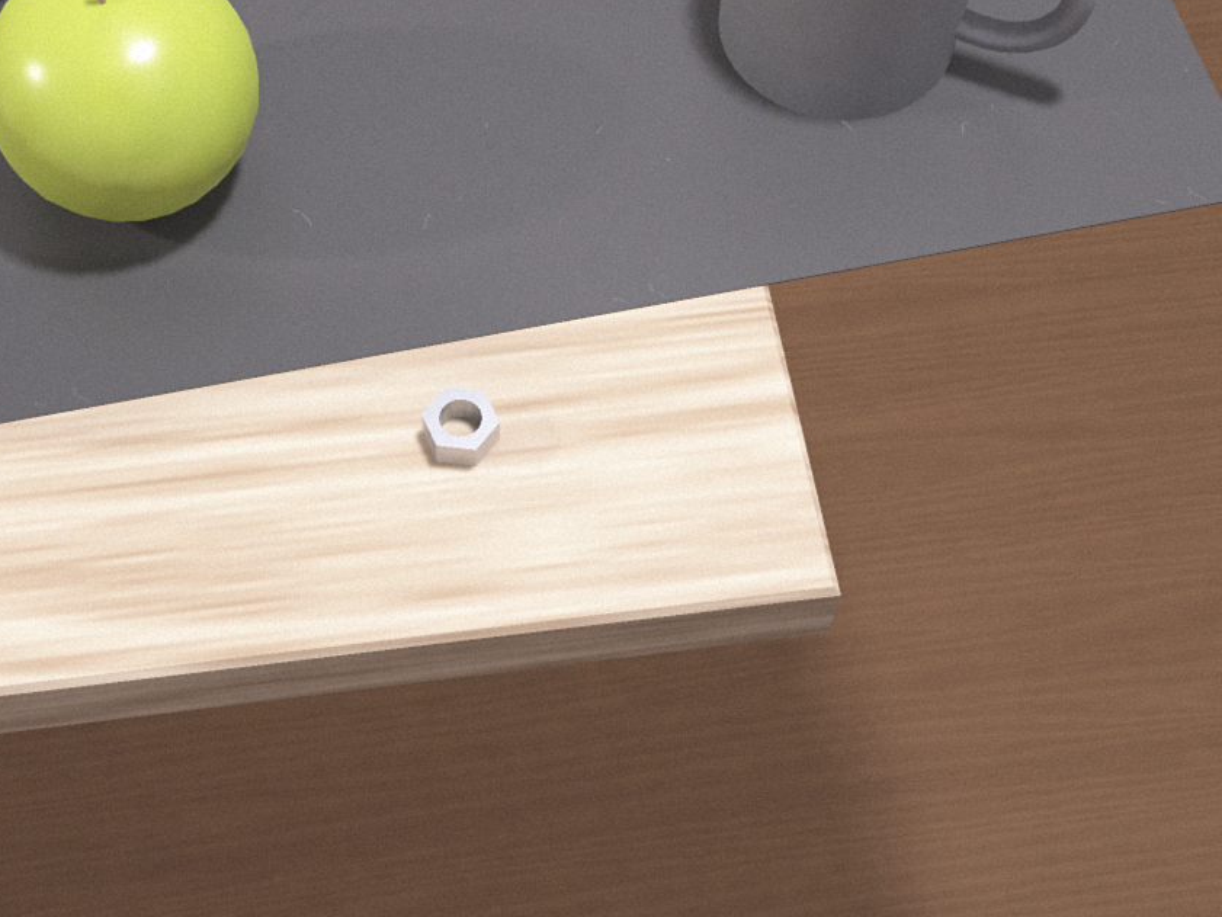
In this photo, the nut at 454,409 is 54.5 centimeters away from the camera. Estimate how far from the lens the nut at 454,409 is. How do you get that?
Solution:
Depth ≈ 54.5 cm (as stated)
There's nothing to calculate: the depth is 54.5 cm.
